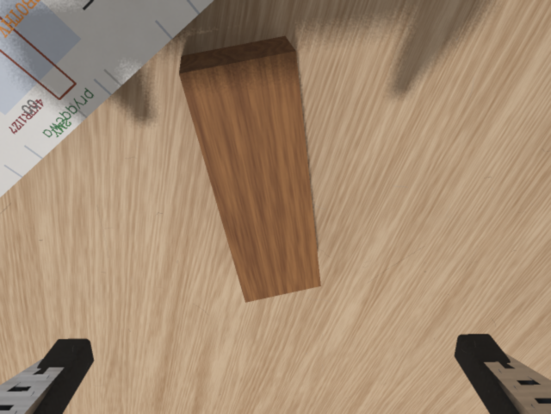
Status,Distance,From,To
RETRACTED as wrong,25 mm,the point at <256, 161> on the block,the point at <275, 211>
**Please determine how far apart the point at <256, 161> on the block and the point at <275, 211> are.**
24 mm

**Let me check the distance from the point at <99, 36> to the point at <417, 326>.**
237 mm

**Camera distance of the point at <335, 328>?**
243 mm

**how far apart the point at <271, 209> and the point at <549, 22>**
127 mm

